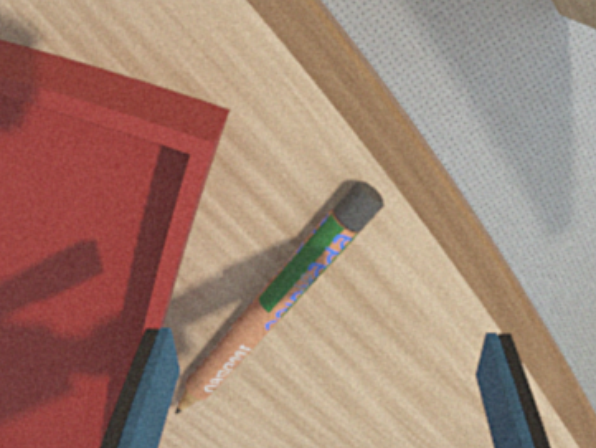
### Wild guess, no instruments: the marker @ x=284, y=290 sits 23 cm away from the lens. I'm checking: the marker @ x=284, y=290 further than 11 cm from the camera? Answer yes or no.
Yes

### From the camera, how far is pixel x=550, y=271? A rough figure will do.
119 cm

